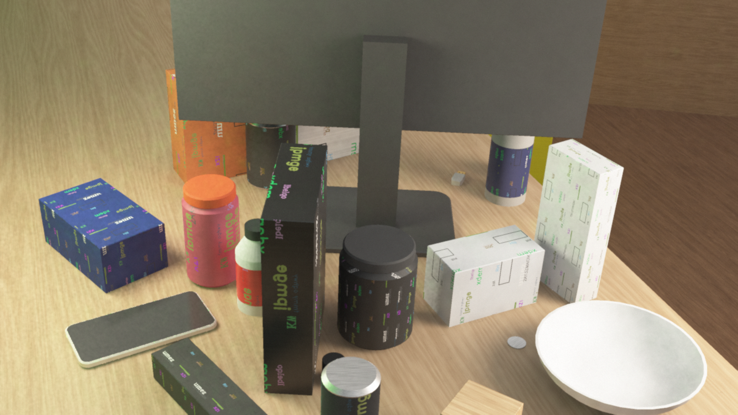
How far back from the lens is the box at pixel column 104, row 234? About 1095 millimeters.
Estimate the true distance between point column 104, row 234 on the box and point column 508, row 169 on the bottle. ~571 millimeters
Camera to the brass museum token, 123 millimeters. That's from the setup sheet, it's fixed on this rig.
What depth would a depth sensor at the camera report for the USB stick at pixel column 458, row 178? 1376 millimeters or so.
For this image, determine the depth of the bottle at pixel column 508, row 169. The depth is 1296 millimeters.
